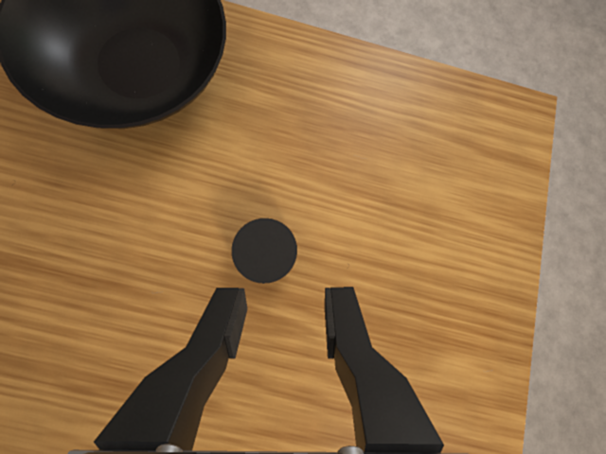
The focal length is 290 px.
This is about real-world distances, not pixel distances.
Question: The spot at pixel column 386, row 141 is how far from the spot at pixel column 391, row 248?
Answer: 11.3 cm.

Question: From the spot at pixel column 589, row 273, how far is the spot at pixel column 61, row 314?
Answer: 156.7 cm.

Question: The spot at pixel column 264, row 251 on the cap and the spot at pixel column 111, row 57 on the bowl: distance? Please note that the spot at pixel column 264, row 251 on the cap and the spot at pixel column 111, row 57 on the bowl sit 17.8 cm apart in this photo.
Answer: 17.8 cm.

